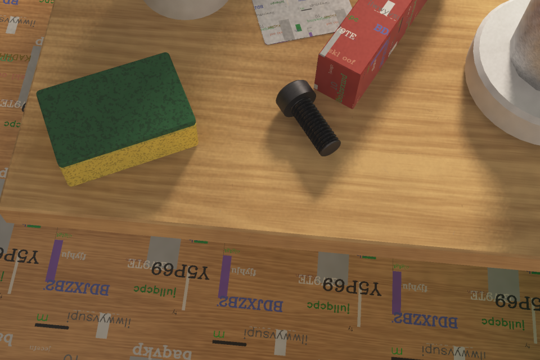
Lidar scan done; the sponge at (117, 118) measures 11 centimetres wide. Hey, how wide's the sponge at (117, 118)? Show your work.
Real size: about 11.0 cm (from the question)
There's nothing to calculate: the width is 11.0 cm.
